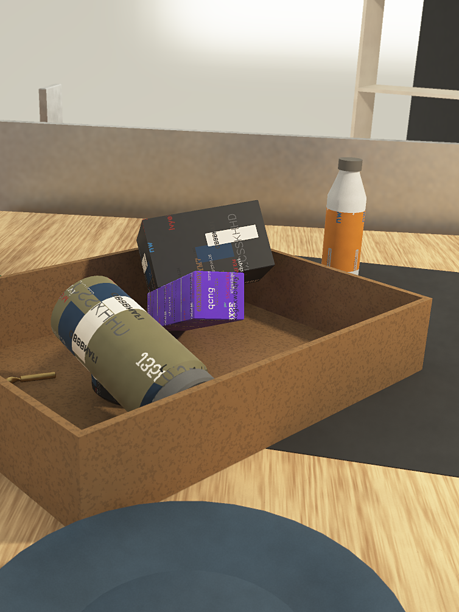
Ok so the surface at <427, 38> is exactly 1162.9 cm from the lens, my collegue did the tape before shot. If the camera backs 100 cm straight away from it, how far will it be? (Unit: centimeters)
1262.9
